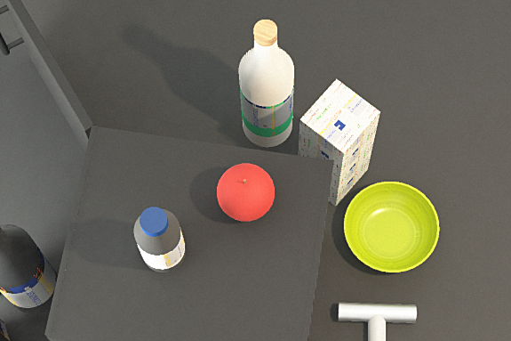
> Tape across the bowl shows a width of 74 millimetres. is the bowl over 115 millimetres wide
no
